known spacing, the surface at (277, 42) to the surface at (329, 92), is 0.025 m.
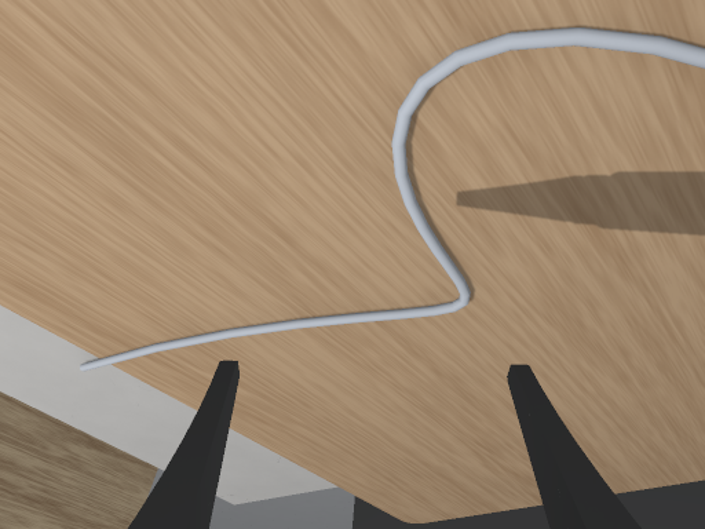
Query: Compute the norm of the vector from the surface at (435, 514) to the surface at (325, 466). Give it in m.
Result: 0.143
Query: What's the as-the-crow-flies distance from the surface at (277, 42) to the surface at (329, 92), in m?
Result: 0.025
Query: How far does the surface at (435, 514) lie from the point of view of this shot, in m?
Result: 0.485
